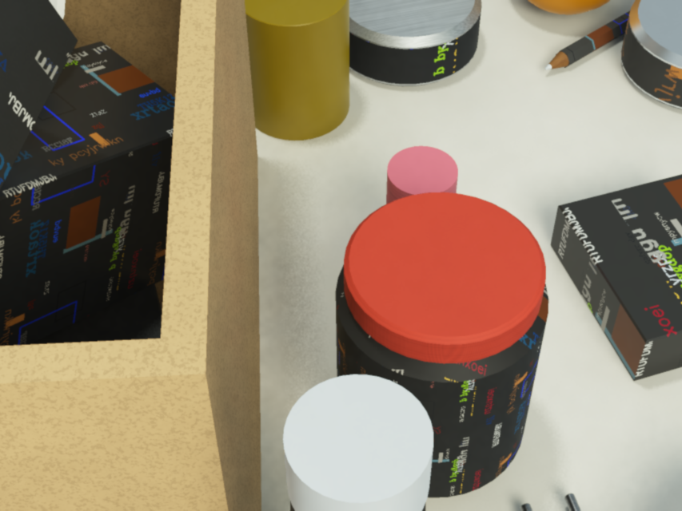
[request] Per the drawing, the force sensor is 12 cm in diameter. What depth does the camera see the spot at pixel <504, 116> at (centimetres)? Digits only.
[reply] 64
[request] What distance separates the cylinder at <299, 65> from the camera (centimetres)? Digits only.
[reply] 58
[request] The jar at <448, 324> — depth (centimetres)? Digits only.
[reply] 40
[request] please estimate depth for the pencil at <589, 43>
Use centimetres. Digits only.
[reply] 66
